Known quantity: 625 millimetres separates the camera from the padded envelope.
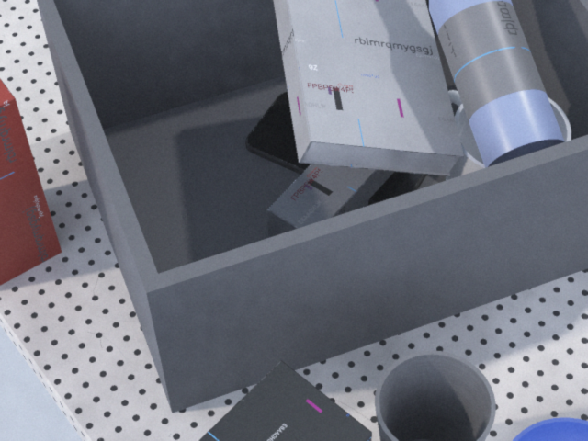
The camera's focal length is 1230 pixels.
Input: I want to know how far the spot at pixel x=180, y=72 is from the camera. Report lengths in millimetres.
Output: ~1076 millimetres
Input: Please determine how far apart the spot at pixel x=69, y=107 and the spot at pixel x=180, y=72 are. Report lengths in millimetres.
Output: ~124 millimetres
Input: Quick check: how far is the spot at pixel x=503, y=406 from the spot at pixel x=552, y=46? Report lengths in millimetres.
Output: ~301 millimetres
